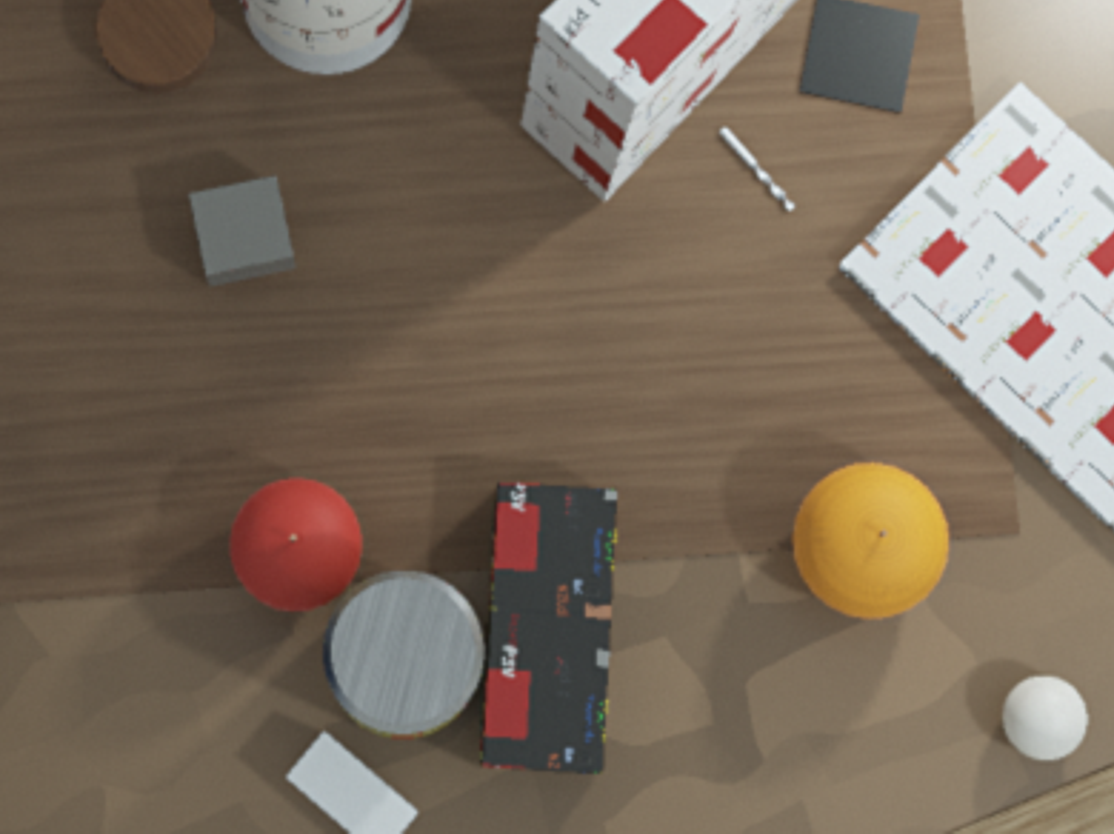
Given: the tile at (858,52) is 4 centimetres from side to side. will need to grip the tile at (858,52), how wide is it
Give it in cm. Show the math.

Physical size = 4.0 cm (as stated)
Answer: 4.0 cm
